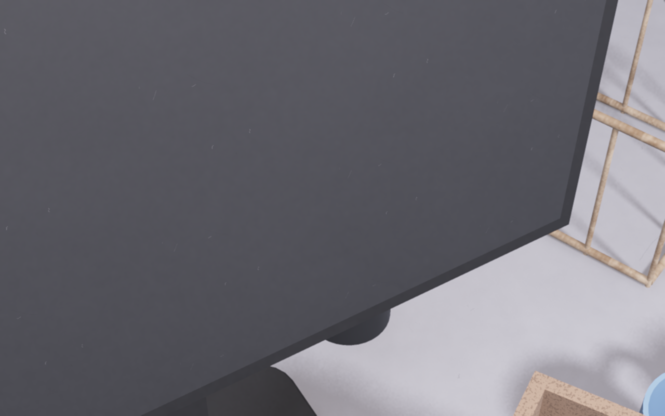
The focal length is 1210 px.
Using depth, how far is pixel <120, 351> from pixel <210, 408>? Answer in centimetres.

21.8 centimetres

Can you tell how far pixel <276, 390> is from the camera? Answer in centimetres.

79.7 centimetres

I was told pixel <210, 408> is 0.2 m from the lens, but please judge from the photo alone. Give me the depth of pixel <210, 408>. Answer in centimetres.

78.7 centimetres

